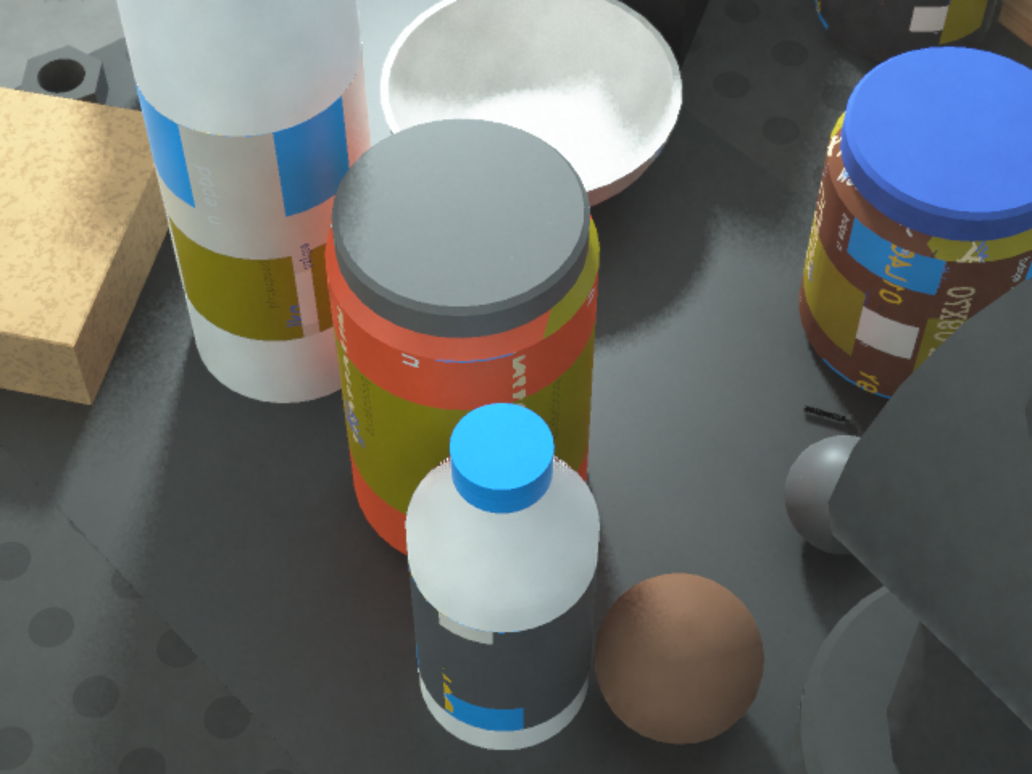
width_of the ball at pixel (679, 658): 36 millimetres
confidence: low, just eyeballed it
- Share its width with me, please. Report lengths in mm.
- It measures about 55 millimetres.
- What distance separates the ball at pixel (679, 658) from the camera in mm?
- Somewhere near 605 millimetres.
